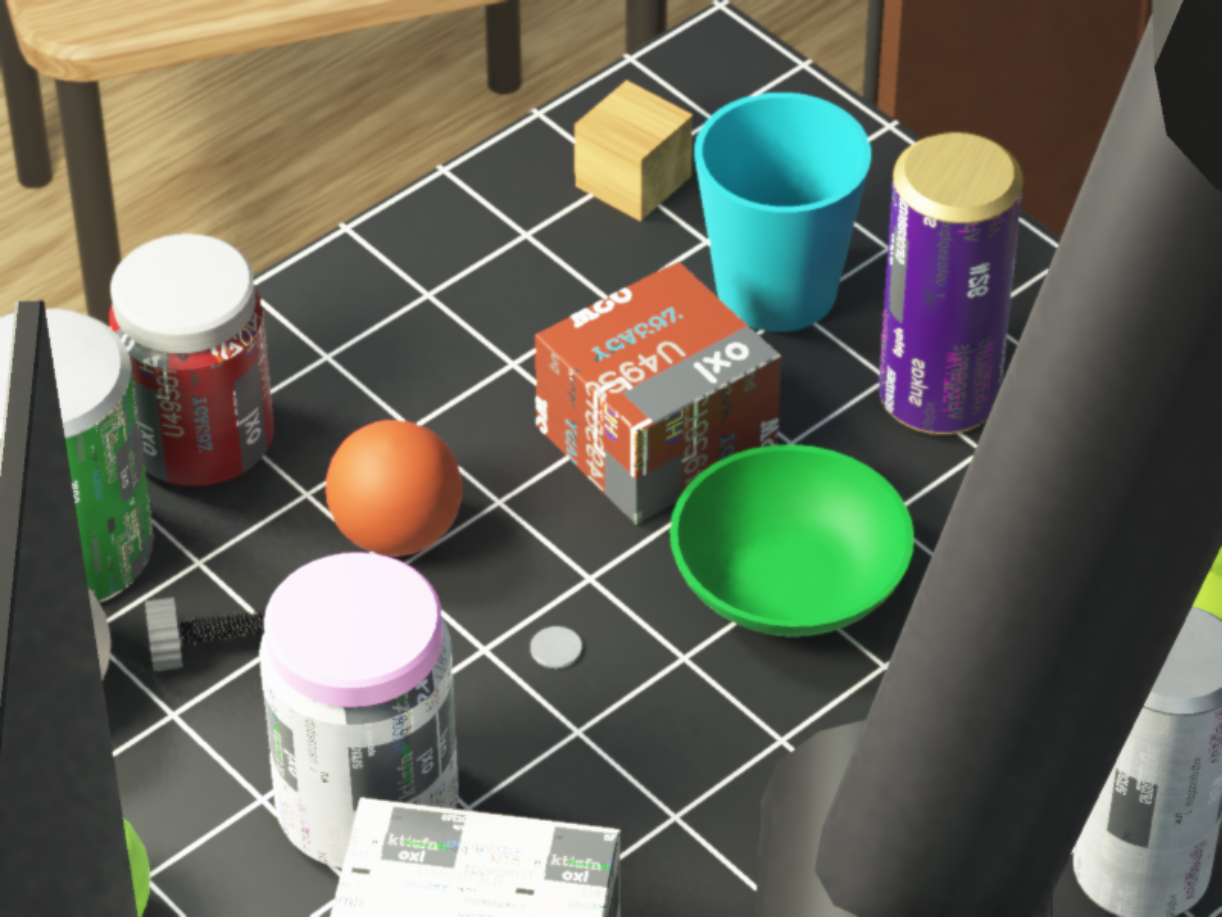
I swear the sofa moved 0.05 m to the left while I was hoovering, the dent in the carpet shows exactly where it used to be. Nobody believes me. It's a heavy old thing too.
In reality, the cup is 0.07 m wide.
